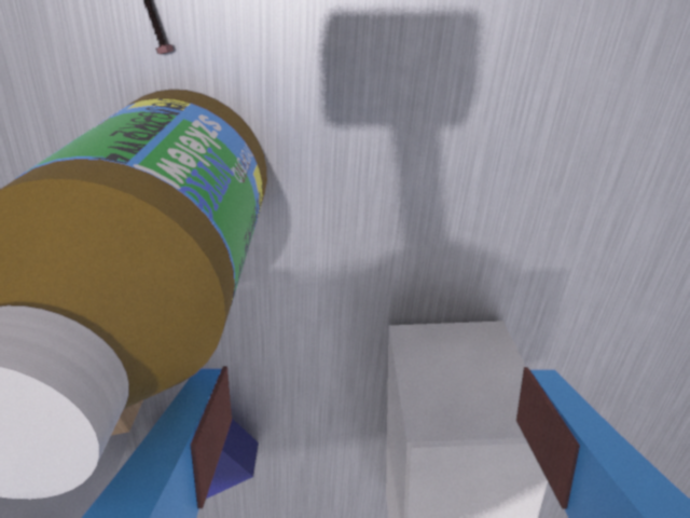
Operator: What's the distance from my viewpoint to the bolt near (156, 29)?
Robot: The depth is 15 centimetres.
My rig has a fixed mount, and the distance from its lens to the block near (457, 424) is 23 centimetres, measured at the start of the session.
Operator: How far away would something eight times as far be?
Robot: That comes to 184 centimetres.
